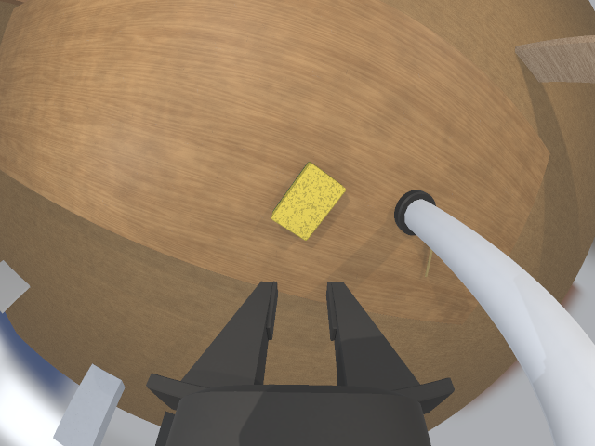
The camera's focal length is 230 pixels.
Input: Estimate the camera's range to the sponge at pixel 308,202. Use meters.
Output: 0.371
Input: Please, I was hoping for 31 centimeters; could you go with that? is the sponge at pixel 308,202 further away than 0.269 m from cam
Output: yes
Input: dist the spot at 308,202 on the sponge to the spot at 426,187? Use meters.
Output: 0.241
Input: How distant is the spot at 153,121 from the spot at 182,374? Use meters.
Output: 2.085
